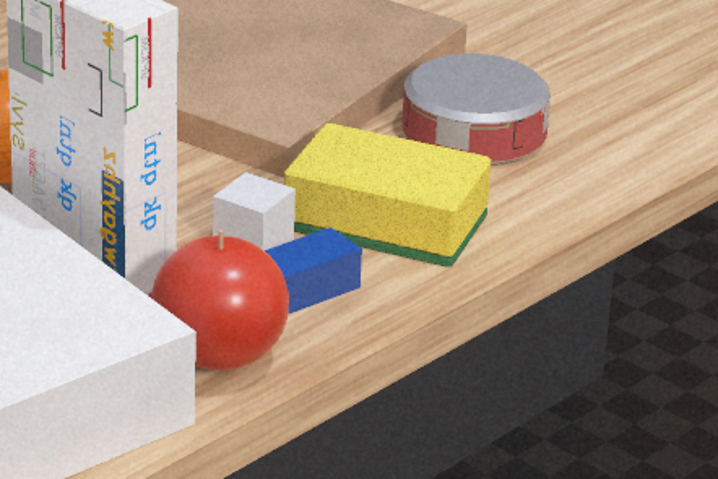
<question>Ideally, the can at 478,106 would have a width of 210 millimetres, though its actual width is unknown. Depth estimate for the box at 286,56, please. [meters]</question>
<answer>~1.53 meters.</answer>
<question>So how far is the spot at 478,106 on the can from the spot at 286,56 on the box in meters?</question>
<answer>~0.14 meters.</answer>
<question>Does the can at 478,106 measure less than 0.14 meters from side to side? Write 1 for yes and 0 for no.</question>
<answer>1</answer>
